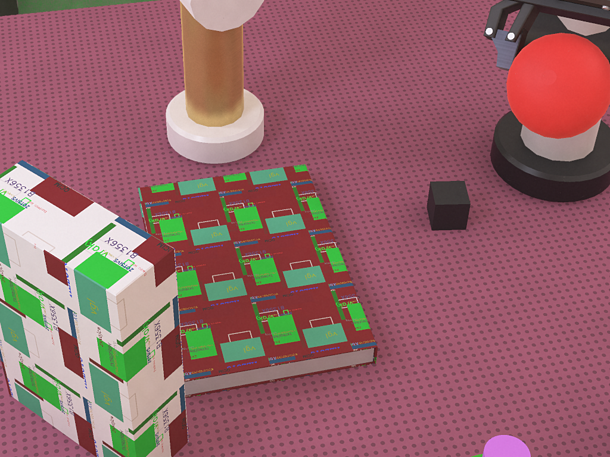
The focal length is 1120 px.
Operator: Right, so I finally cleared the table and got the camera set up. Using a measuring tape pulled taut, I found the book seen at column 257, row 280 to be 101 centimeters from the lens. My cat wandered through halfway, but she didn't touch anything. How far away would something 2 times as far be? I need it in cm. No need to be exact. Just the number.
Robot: 202
